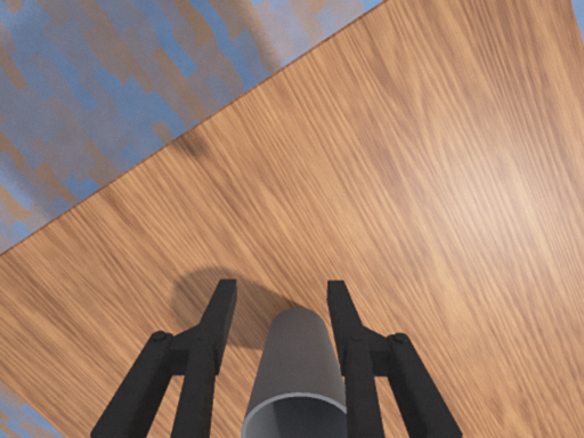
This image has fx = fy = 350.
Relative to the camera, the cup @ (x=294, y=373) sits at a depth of 232 millimeters.
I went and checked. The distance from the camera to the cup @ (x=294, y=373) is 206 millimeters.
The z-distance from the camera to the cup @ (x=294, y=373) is 206 millimeters.
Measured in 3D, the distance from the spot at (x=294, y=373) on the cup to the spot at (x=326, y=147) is 144 millimeters.
